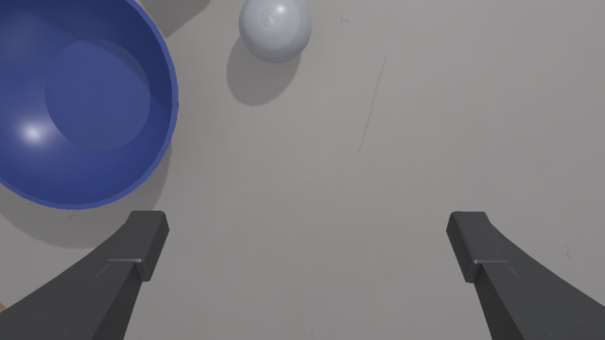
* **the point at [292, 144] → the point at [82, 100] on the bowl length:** 13.2 cm
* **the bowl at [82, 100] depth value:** 25.3 cm
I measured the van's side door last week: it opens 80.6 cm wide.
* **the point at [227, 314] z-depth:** 27.1 cm
